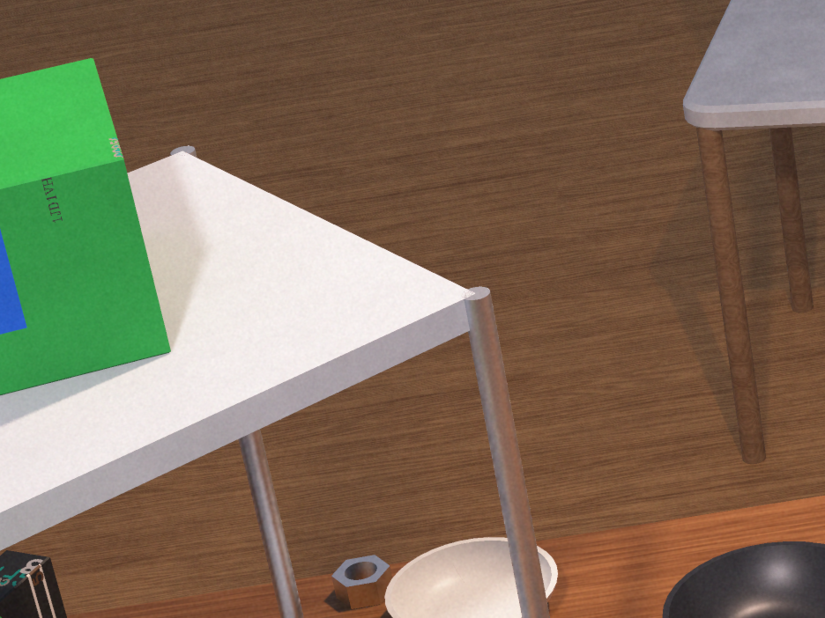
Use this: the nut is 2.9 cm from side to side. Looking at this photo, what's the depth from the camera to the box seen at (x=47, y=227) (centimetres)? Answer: 93.3 cm
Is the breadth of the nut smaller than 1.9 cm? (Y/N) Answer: N
